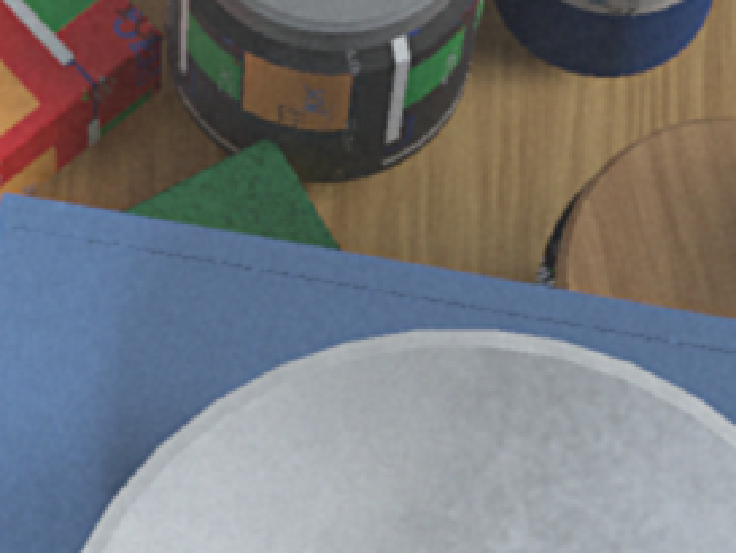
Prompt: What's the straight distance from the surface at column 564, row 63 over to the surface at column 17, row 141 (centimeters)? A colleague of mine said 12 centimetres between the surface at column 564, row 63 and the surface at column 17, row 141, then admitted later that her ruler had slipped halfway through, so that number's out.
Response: 14.9

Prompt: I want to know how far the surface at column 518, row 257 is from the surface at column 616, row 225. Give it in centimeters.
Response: 10.6

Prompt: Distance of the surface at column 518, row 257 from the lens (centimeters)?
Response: 118.5

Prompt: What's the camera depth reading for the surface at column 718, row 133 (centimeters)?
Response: 109.1

